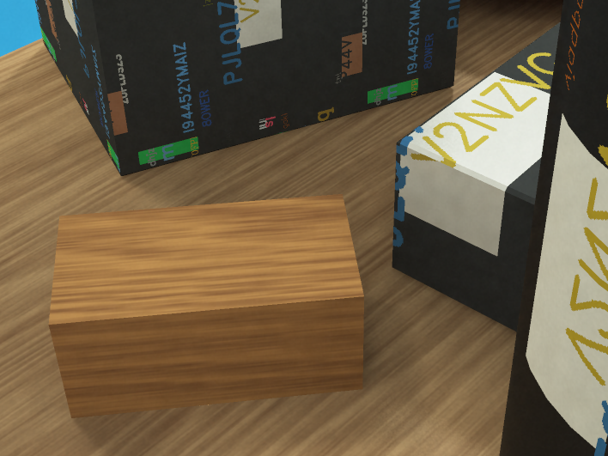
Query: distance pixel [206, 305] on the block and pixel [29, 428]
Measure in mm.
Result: Around 43 millimeters.
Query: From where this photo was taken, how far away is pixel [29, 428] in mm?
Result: Pixel [29, 428] sits about 213 millimeters away.
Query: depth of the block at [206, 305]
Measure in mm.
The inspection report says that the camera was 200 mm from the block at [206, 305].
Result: The depth is 200 millimeters.
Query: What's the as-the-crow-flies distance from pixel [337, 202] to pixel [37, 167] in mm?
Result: It comes to 90 millimeters.
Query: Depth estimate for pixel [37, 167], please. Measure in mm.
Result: The depth is 276 millimeters.
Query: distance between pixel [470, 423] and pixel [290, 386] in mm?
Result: It comes to 35 millimeters.
